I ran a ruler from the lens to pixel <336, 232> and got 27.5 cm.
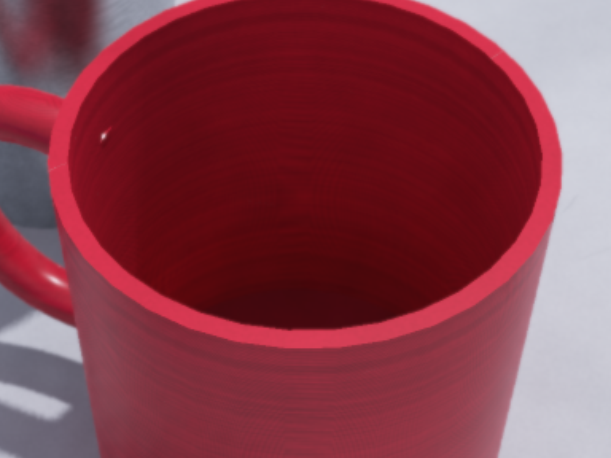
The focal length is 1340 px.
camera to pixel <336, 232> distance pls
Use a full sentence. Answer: Measured from the camera, pixel <336, 232> is 27.5 cm away.
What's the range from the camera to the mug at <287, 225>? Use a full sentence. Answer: In camera coordinates, the mug at <287, 225> has a depth of 27.4 cm.
